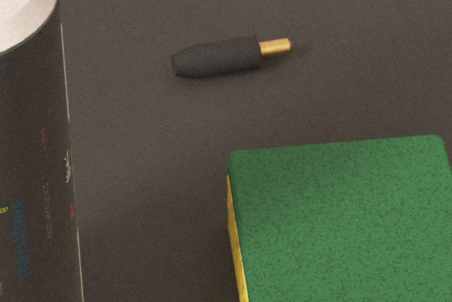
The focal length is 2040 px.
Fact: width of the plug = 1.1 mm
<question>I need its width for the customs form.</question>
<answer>1.1 mm can't be right. It looks like about 1.1 centimetres.</answer>
